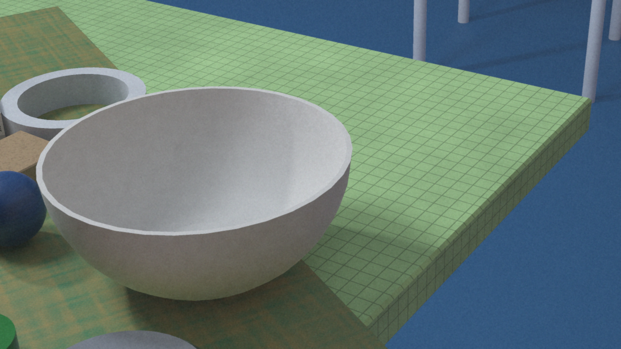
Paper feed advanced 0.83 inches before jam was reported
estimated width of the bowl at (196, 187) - 5.8 inches
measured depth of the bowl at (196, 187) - 23.8 inches
